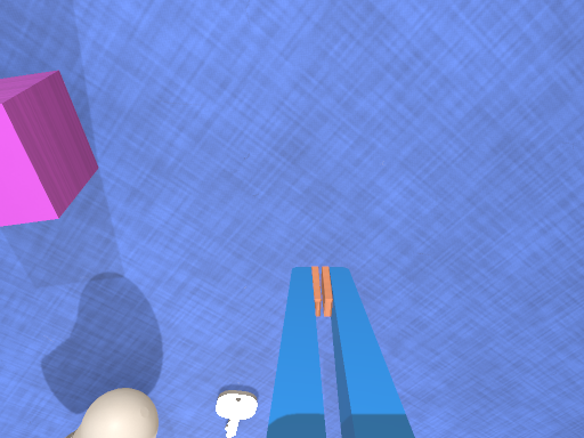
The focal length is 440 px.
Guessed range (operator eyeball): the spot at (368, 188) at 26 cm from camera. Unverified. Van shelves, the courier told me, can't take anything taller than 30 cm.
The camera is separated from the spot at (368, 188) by 21 cm.
